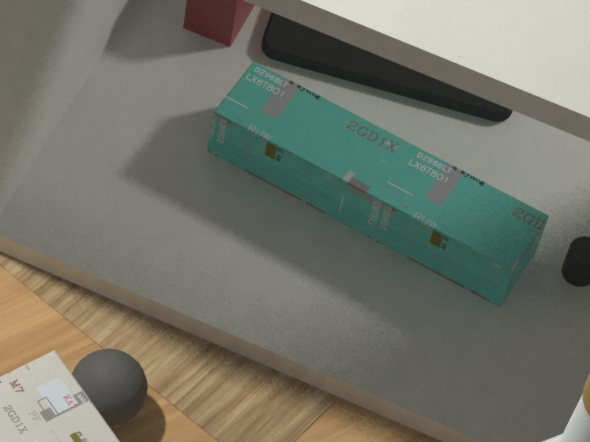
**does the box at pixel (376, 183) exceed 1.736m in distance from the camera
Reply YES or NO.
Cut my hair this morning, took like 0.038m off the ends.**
NO.

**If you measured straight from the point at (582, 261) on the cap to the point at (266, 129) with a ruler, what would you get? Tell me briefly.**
approx 0.183m

